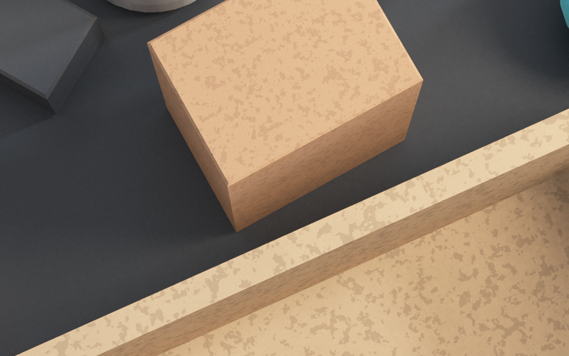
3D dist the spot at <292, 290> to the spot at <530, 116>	10.8 centimetres
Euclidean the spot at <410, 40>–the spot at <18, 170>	14.7 centimetres
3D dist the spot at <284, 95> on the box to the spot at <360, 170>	9.5 centimetres
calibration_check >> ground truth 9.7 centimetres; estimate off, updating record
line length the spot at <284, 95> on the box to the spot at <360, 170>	9.7 centimetres
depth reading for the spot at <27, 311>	62.8 centimetres
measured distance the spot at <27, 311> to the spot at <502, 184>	17.5 centimetres
